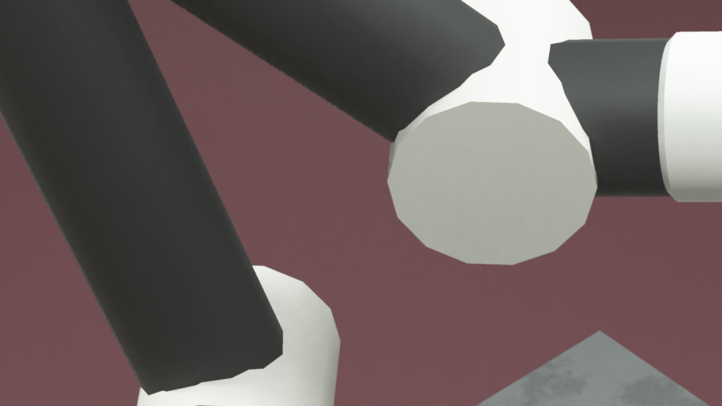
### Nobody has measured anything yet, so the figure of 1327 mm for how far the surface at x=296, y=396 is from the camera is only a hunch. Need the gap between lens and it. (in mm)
I'd estimate 1137 mm.

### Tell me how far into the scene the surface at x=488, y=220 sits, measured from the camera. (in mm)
The depth is 1110 mm.

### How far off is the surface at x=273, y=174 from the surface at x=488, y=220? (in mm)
1683 mm or so.

